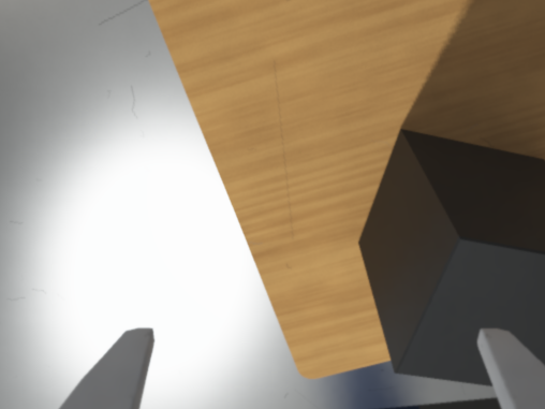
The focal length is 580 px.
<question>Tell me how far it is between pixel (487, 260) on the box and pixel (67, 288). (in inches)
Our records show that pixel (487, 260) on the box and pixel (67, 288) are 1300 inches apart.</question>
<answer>About 9.1 inches, going by the photo. Is 1300 inches a typo?</answer>
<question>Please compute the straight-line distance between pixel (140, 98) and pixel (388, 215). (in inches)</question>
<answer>5.2 inches</answer>
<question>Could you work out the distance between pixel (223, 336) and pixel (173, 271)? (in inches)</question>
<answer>2.3 inches</answer>
